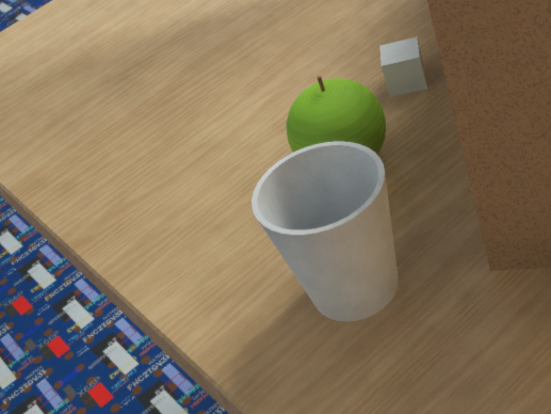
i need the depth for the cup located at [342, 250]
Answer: 431 millimetres.
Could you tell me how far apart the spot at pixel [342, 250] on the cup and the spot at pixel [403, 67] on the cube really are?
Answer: 210 millimetres.
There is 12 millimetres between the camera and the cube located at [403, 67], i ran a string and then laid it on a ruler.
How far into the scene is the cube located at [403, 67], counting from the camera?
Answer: I think there's been a mix-up: it looks like 599 millimetres, not 12 millimetres.
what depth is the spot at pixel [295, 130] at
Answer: 542 millimetres.
